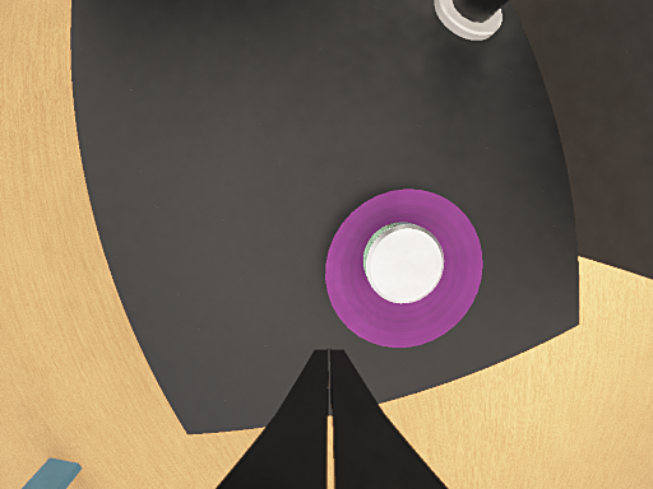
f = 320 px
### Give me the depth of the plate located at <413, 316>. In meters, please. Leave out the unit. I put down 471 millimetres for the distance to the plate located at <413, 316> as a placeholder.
0.366

